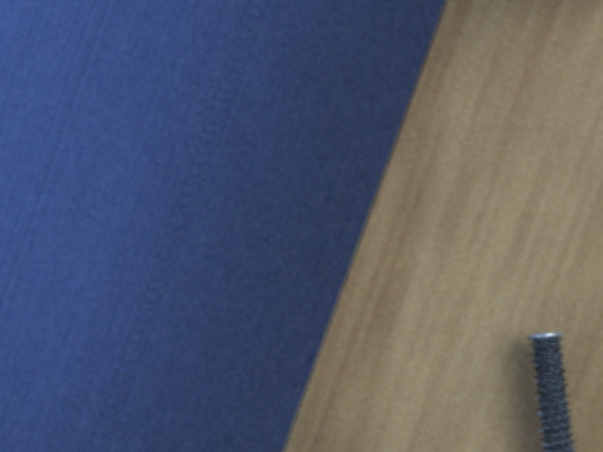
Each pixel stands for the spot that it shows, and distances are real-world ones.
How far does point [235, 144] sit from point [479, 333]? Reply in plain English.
About 40 centimeters, straight-line.
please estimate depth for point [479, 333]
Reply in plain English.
Point [479, 333] sits about 29 centimeters away.
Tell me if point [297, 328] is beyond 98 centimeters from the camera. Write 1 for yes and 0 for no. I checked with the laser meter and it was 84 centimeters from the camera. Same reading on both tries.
0
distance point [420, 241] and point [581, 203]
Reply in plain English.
It comes to 5 centimeters.
